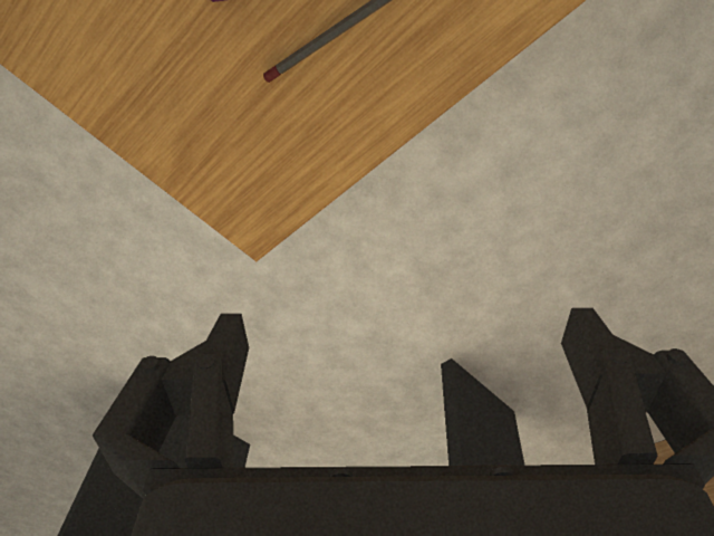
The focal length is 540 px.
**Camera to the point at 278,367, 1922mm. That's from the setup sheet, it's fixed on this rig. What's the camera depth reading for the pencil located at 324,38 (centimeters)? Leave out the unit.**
45.7

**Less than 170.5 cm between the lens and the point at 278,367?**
No.

